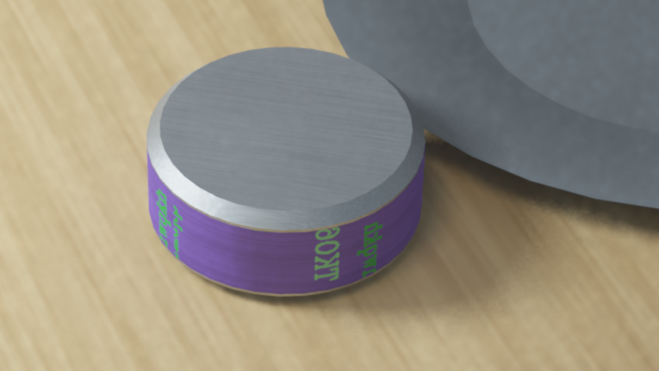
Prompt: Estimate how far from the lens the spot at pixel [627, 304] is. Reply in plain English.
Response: Maybe 84.5 cm.

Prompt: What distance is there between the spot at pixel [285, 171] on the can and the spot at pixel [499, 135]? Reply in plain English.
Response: I get 8.3 cm.

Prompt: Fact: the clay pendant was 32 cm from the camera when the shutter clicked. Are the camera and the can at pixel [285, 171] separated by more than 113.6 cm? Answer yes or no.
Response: No.

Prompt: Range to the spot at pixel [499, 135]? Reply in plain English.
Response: I'd say 88.1 cm.

